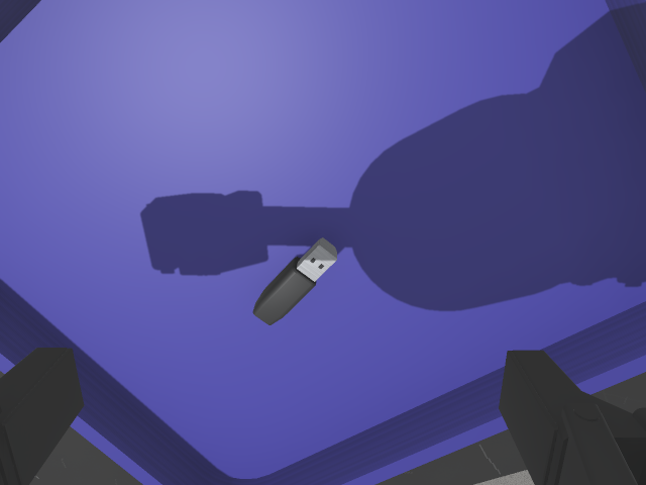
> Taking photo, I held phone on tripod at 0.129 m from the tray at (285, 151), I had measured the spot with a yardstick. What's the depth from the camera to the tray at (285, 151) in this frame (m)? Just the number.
0.129
